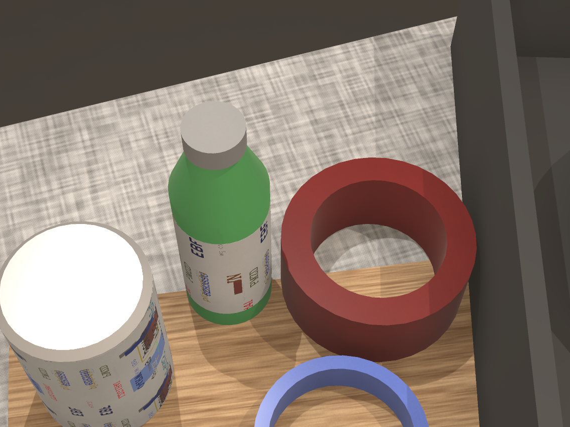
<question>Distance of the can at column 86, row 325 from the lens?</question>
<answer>Looks like 427 millimetres.</answer>
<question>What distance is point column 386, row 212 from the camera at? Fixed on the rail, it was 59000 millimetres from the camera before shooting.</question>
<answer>I think there's been a mix-up: it looks like 572 millimetres, not 59000 millimetres.</answer>
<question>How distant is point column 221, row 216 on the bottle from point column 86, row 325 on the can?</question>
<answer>Just about 81 millimetres.</answer>
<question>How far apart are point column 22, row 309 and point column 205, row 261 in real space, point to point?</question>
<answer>99 millimetres</answer>
